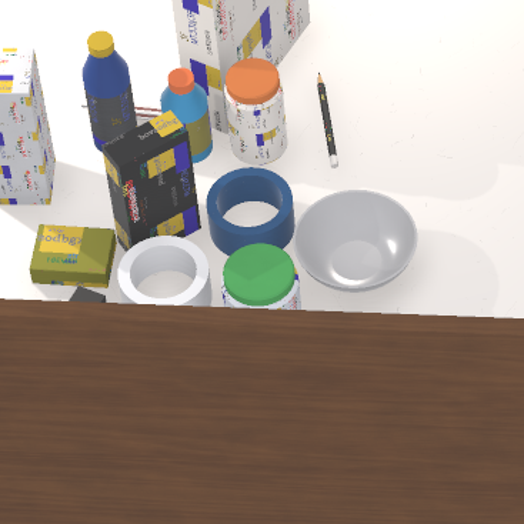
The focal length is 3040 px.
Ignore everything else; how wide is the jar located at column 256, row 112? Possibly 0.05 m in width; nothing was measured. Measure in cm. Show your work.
Depth ~ 351.4 cm
Edge pixels: (228, 114), (283, 108)
Size in pixels = sqrt((283 - 228)**2 + (114 - 108)**2) = 55 px
True size = depth * size in pixels / focal length = 351.4 * 55 / 3040 = 6.4 cm
